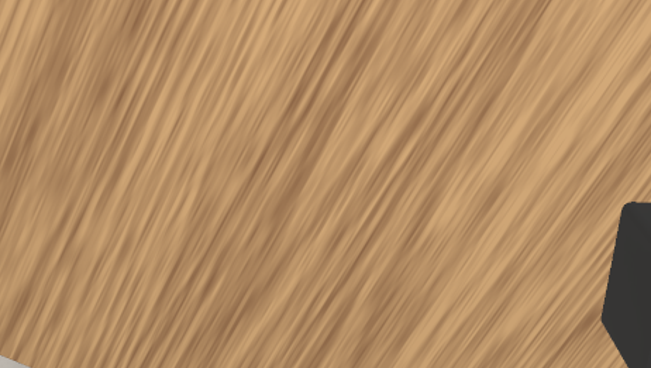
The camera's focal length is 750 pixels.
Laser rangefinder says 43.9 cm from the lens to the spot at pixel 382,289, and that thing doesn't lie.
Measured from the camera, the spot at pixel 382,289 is 43.9 cm away.
